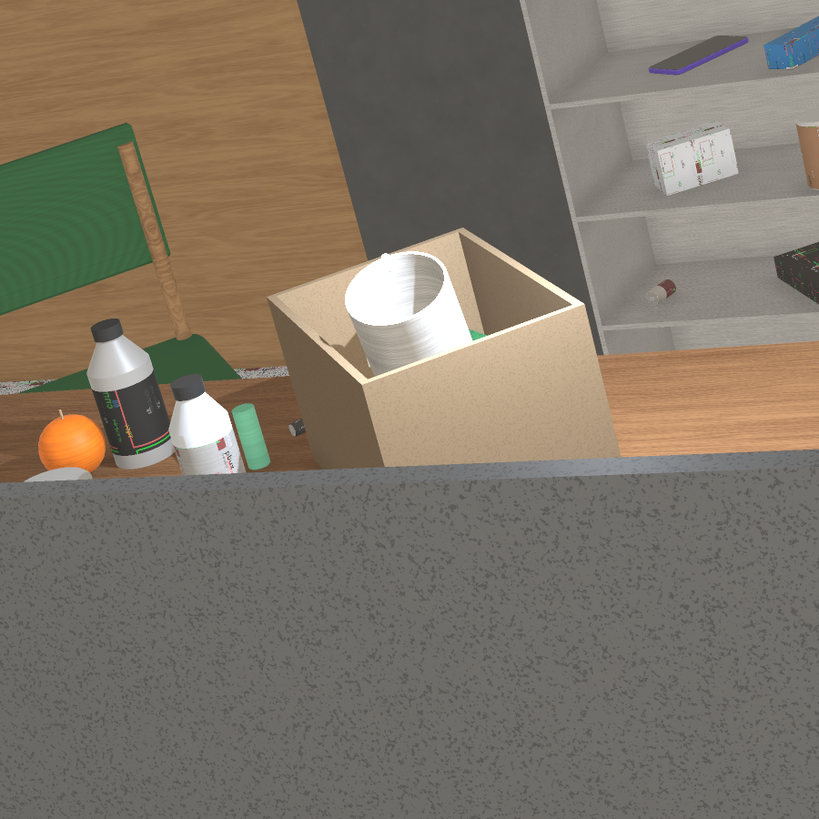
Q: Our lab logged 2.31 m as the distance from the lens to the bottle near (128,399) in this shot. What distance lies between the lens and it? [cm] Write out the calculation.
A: Depth = 231.0 cm (given)
Answer: 231.0 cm
